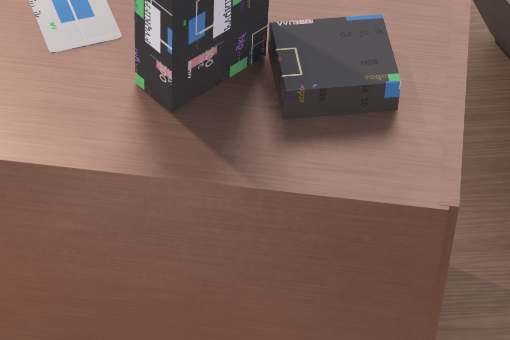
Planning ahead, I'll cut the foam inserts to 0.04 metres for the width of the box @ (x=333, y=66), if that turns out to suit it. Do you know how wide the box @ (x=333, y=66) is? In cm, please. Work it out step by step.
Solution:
Distance from the camera ≈ 129.4 cm
Opposite edges: (272, 71), (395, 61)
Apparent size = √((395 − 272)² + (71 − 61)²) = 123 px
Focal length ≈ 1870 px
Physical size = distance from the camera × apparent size ÷ focal length = 129.4 × 123 ÷ 1870 = 8.5 cm
